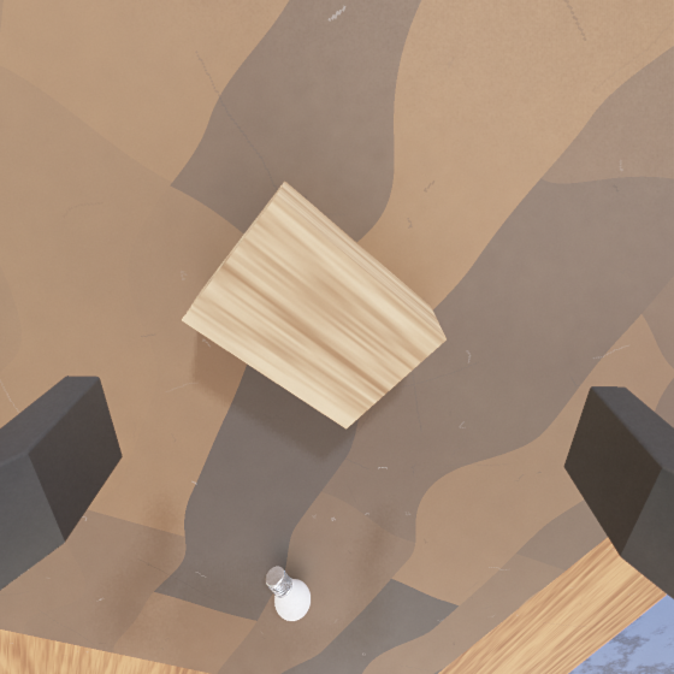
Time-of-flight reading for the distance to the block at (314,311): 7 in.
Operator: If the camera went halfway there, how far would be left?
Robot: 3.5 in.
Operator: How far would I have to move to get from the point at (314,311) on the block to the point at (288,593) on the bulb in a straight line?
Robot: 9.2 in.
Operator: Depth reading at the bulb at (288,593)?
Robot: 11.9 in.
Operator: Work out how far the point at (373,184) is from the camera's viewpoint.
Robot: 7.3 in.
